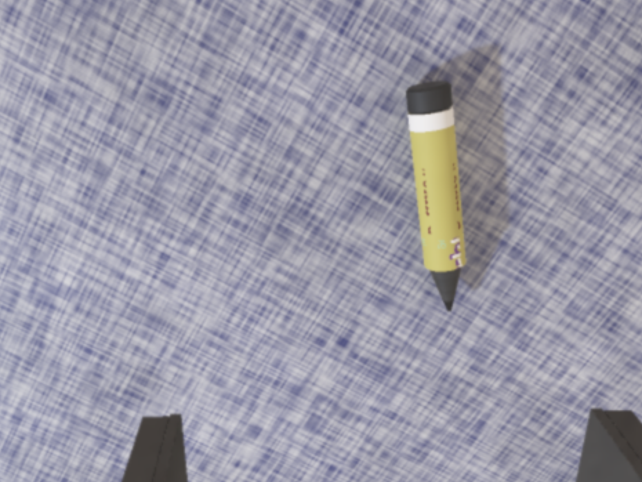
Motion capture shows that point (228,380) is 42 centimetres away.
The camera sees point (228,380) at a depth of 42 centimetres.
